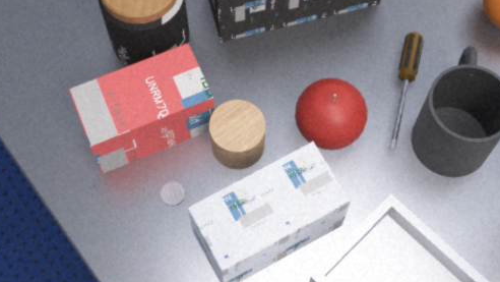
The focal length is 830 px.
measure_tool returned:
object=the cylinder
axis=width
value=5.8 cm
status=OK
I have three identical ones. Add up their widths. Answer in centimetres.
17.4 cm.
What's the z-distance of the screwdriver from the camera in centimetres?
96.3 cm.
